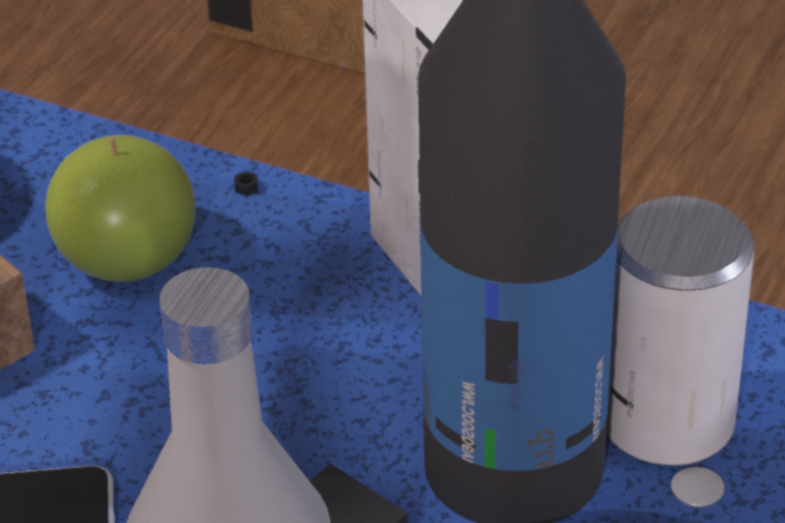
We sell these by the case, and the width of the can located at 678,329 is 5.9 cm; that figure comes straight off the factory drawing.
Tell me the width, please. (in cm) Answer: It's 5.9 cm, as stated.
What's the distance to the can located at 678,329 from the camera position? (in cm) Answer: 104.5 cm from the camera.
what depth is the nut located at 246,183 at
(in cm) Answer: 126.6 cm.
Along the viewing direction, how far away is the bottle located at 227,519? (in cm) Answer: The depth is 79.9 cm.
